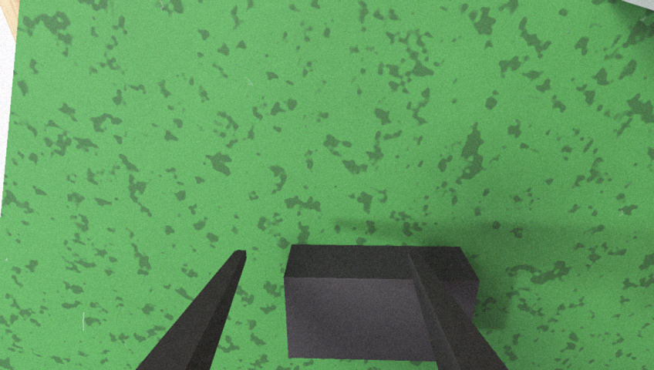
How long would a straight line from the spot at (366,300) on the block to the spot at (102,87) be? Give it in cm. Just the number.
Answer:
16.1
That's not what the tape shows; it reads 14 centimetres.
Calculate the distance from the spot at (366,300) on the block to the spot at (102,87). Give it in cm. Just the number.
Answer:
14
